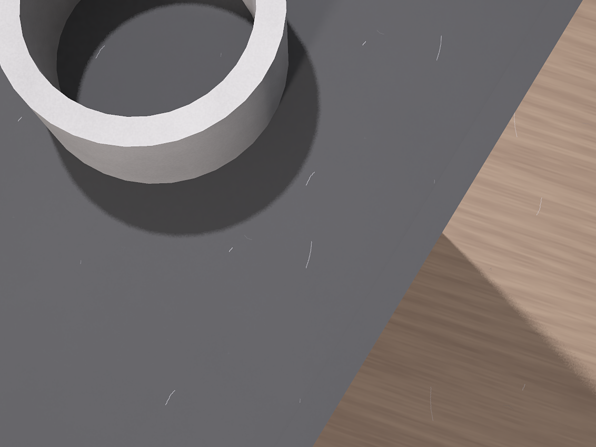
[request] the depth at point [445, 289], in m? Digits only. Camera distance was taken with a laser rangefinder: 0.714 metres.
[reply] 0.714
